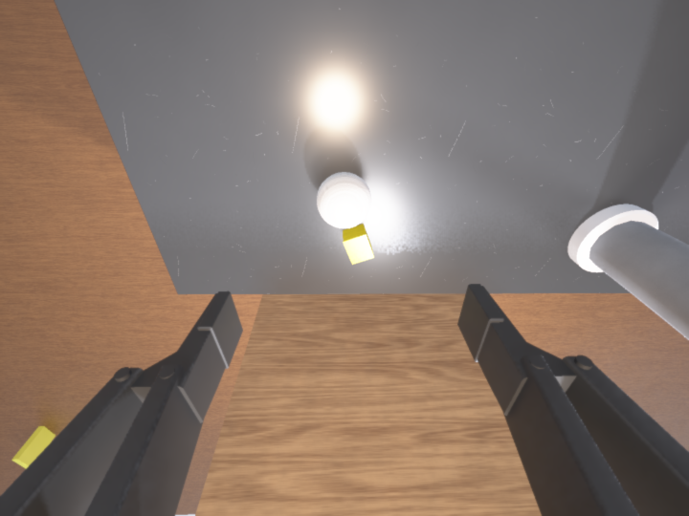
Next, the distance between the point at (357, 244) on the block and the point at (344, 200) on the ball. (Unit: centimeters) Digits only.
7.2
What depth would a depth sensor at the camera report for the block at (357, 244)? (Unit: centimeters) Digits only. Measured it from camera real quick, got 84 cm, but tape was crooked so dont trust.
31.8
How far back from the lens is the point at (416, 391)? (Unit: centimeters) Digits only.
65.2
